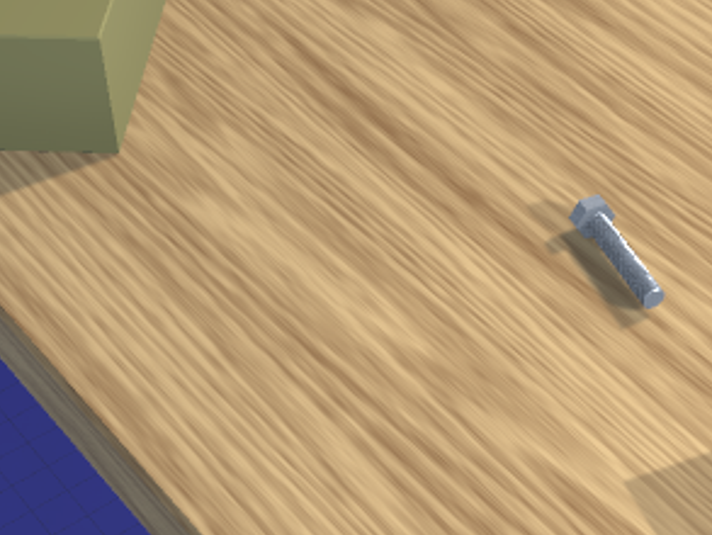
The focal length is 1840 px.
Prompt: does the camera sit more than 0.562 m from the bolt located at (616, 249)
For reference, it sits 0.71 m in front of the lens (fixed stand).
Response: yes

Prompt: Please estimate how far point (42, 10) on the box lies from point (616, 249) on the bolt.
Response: ~0.254 m

